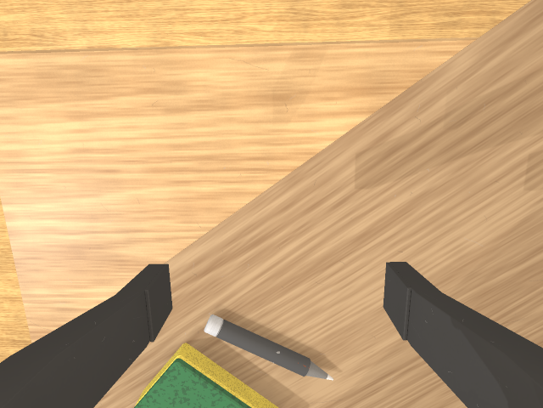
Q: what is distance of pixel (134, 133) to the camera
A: 22.7 centimetres.
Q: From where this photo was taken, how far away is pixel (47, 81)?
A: 22.1 centimetres.
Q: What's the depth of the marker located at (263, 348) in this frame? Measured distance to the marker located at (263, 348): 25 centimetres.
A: 25 centimetres.
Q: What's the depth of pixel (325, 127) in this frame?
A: 22.3 centimetres.
